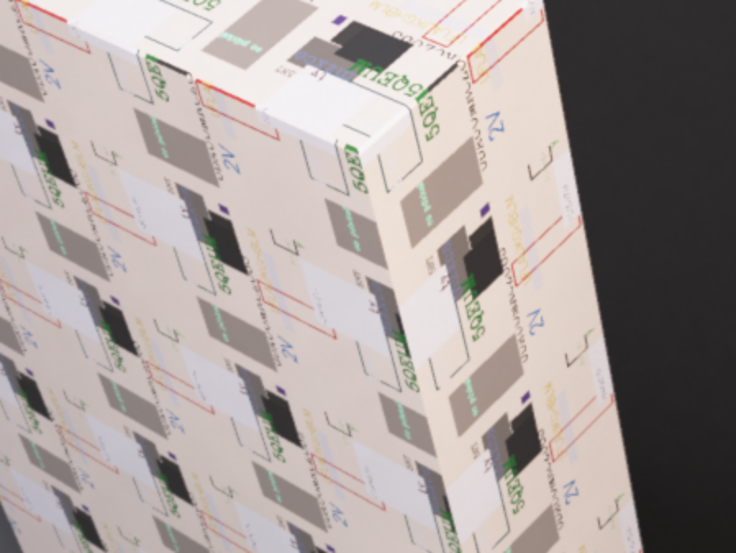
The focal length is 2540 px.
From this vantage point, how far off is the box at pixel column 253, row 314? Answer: 54.4 cm
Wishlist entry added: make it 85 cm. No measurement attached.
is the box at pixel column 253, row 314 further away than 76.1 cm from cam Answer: no
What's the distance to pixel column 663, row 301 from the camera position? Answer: 66.1 cm
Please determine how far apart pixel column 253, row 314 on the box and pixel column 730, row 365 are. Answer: 16.7 cm
